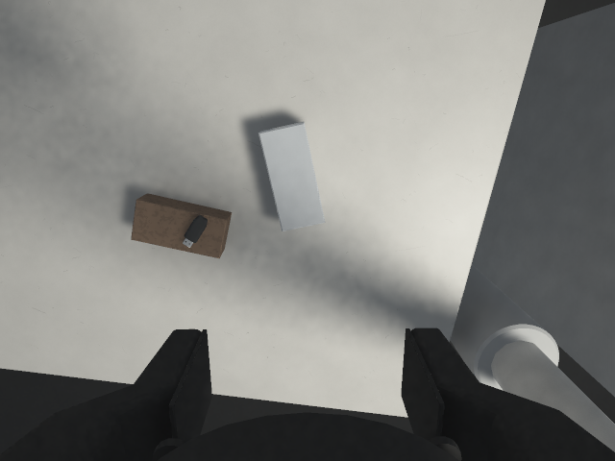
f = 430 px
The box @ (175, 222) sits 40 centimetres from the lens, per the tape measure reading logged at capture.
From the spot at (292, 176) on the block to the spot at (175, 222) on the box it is 11.9 centimetres.
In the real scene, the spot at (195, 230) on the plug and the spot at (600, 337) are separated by 67.1 centimetres, point to point.
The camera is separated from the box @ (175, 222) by 40 centimetres.
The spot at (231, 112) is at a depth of 40.4 centimetres.
